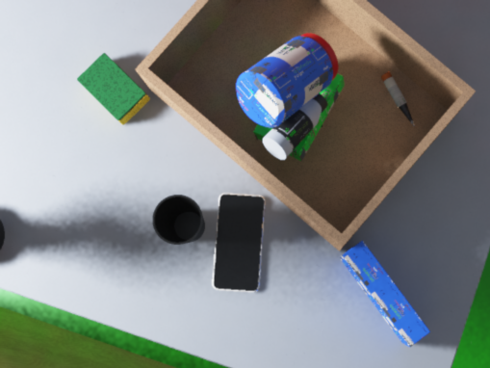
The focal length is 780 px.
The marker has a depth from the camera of 49.1 inches.
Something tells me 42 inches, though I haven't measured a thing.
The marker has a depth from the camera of 49.1 inches.
